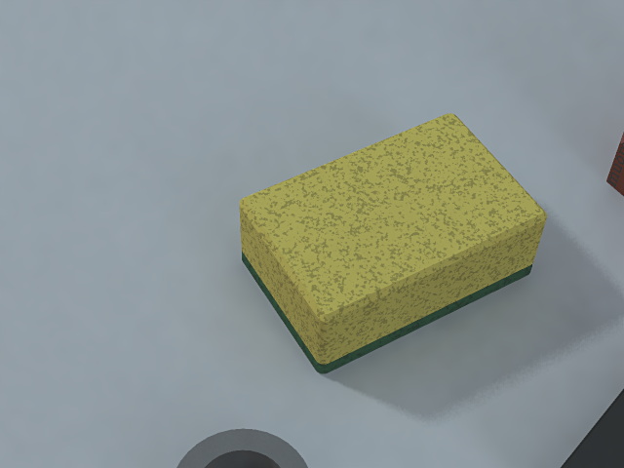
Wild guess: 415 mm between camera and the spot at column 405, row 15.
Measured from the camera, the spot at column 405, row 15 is 542 mm away.
